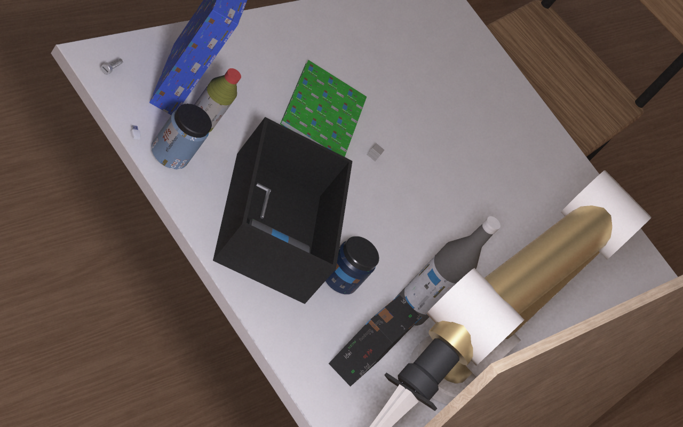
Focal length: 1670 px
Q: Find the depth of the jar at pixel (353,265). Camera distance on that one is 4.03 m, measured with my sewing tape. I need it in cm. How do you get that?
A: Depth = 403.0 cm (as stated)
No estimate is needed, so the answer is 403.0 cm.
